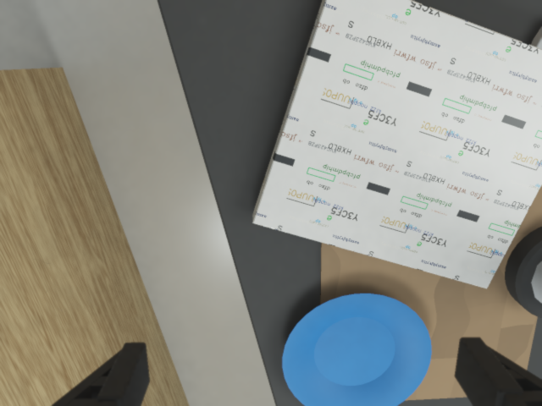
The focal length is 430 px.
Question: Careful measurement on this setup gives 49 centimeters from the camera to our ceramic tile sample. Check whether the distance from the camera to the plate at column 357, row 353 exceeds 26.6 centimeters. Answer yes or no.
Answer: yes

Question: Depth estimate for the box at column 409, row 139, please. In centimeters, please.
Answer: 33.4

